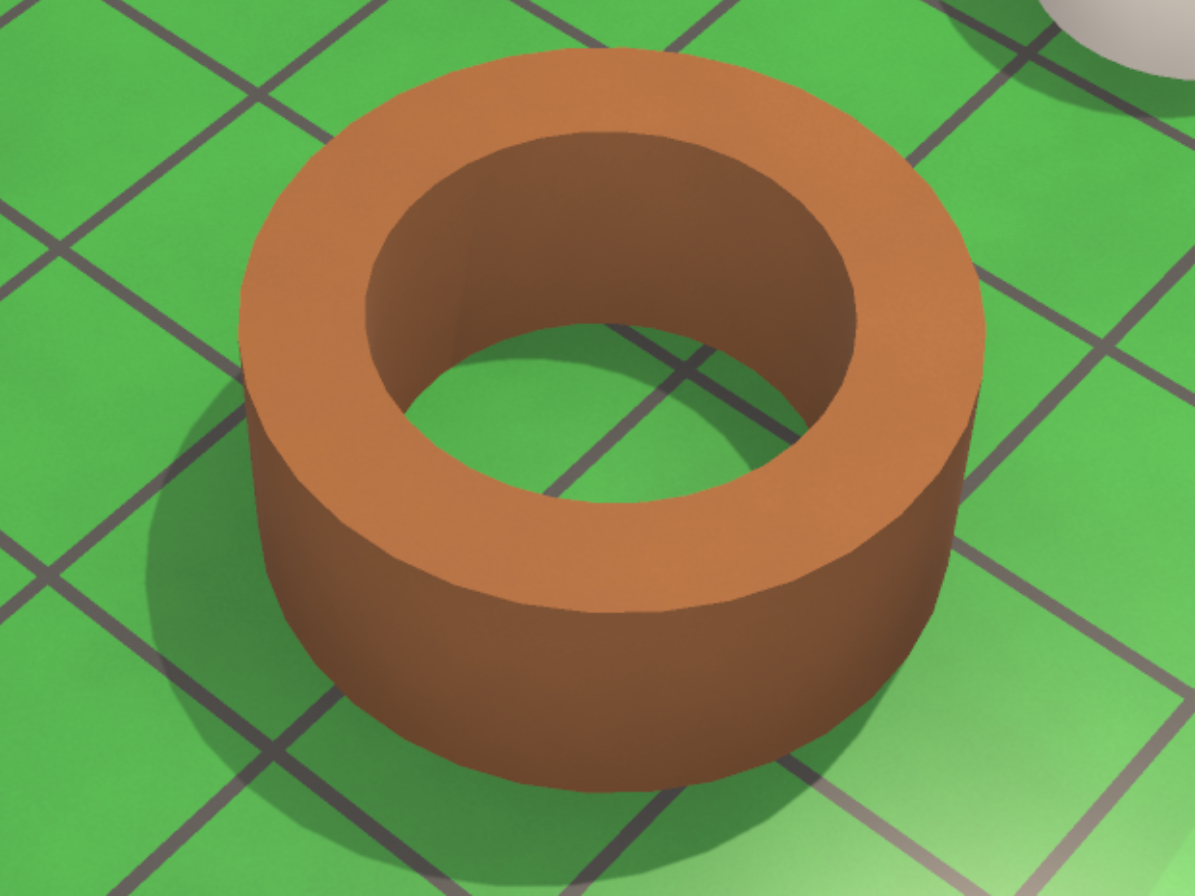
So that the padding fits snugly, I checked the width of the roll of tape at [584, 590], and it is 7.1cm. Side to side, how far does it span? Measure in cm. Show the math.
True size = 7.1 cm (as stated)
No estimate is needed, so the answer is 7.1 cm.
